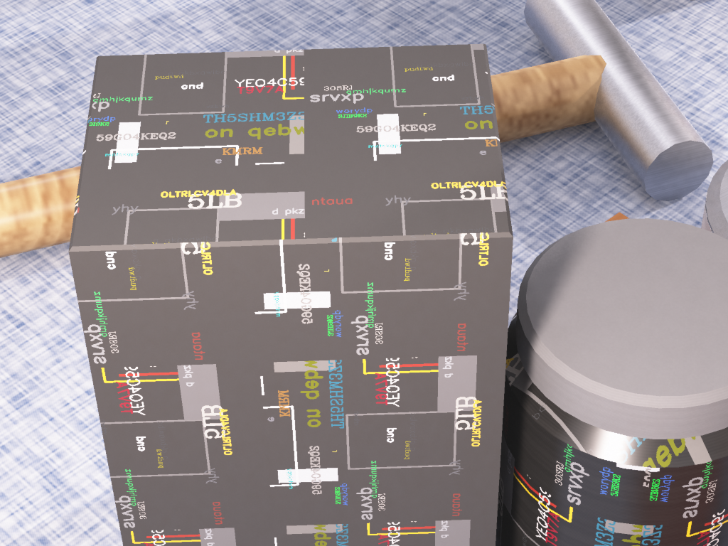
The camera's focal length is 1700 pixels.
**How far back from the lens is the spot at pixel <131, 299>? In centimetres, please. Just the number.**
37

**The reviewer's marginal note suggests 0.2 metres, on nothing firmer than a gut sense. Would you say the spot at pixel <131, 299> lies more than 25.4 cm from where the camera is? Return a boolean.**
True

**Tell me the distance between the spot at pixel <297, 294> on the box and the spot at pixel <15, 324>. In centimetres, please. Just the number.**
22.3

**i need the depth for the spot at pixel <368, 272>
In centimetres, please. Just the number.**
36.6

